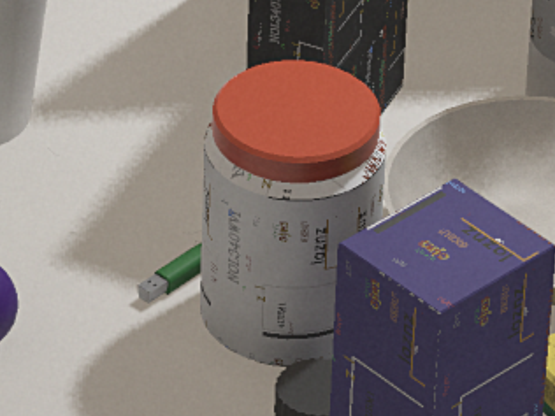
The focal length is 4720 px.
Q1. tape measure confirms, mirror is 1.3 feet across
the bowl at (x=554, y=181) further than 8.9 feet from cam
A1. no

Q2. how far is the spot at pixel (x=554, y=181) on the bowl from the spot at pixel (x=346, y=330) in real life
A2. about 0.8 feet

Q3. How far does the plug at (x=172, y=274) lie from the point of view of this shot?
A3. about 7.2 feet

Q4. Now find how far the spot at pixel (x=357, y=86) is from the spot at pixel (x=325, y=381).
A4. about 0.4 feet

